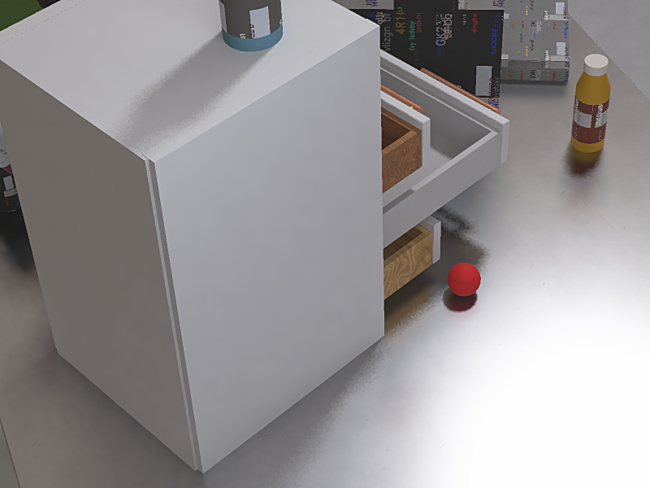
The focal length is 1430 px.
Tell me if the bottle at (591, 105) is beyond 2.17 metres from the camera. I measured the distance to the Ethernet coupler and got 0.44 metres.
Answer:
no
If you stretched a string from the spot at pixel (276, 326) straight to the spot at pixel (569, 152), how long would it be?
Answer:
I get 0.58 metres.
